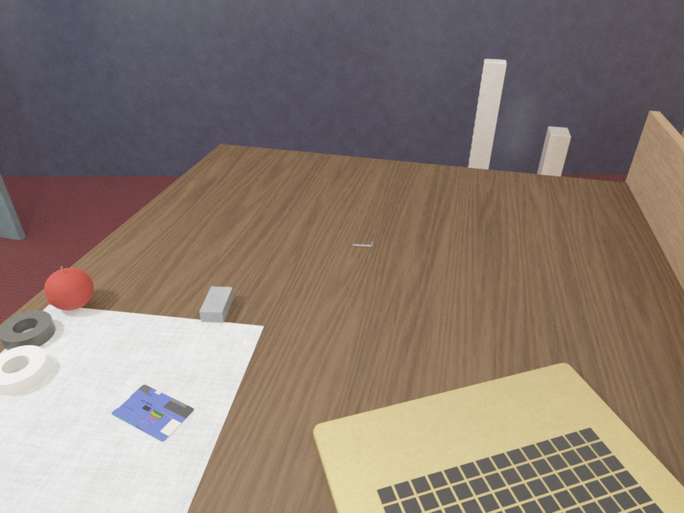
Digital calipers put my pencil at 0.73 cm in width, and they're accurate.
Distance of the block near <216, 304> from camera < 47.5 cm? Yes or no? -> No
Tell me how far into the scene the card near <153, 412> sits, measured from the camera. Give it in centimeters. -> 61.3
